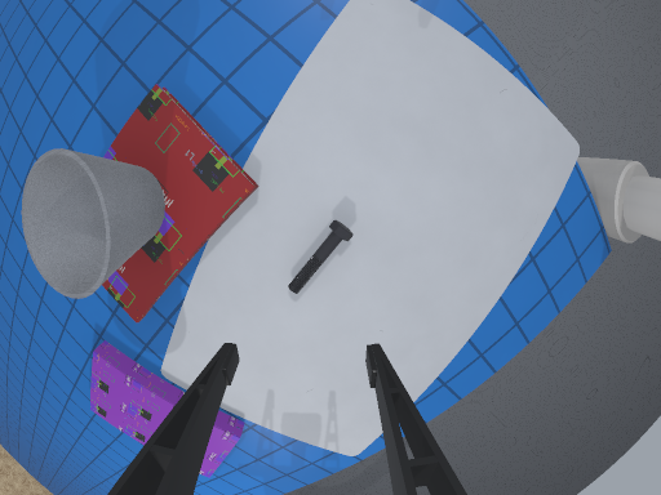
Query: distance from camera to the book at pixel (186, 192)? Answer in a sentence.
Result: The depth is 0.198 metres.
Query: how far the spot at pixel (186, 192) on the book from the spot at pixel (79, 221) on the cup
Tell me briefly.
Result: Approximately 0.091 metres.
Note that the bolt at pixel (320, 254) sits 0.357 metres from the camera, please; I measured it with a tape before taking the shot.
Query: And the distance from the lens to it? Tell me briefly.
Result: 0.357 metres.
